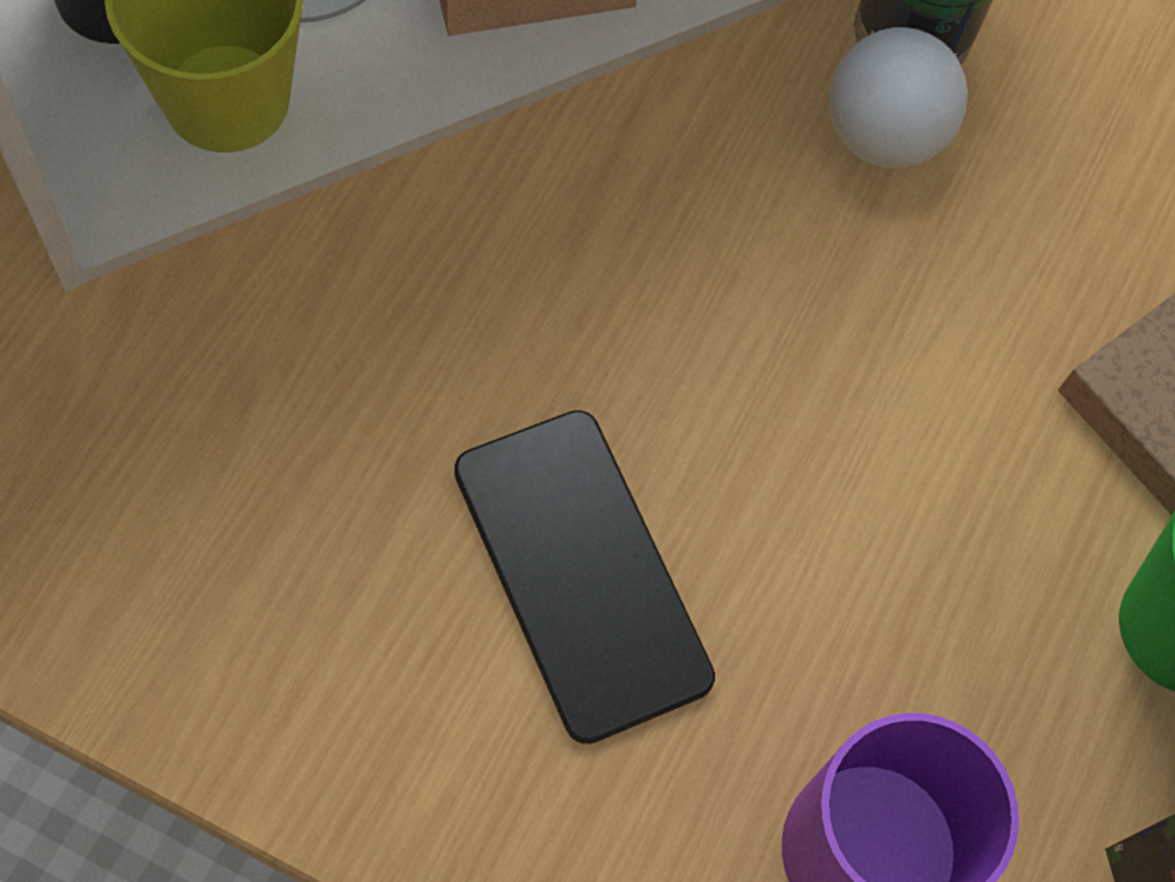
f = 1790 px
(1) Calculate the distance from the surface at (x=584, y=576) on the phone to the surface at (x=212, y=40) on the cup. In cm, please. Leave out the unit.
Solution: 32.3
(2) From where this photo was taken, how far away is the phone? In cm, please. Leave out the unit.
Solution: 80.3
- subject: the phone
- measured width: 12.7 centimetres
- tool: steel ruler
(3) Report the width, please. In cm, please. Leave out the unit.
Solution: 12.7
